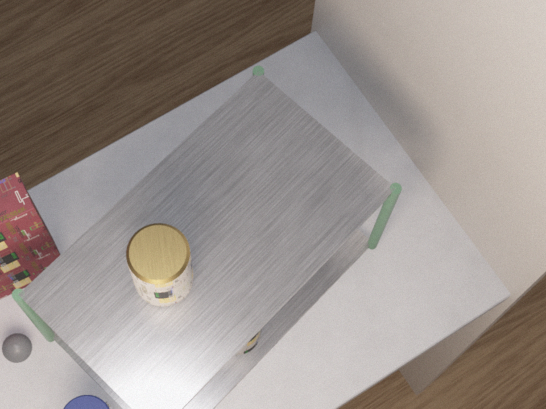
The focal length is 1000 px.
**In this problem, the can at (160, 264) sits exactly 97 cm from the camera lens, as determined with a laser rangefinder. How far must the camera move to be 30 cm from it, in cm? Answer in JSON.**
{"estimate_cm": 67}

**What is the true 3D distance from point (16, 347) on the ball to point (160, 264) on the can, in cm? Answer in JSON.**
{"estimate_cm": 32.3}

